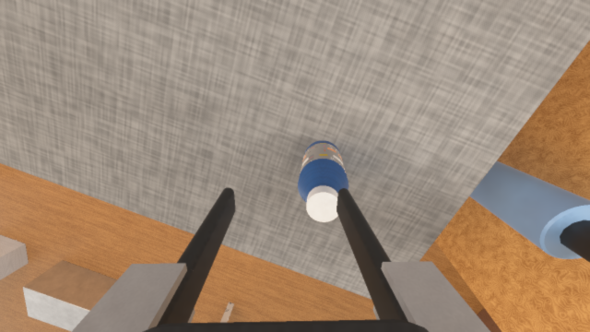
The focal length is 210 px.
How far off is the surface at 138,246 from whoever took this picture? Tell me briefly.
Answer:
Depth: 169.6 centimetres.
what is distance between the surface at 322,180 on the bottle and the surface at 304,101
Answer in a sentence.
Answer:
My estimate is 13.5 centimetres.
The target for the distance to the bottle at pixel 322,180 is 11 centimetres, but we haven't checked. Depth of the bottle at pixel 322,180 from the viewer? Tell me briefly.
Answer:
Around 20.3 centimetres.
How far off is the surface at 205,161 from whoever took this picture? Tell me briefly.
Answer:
34.1 centimetres or so.
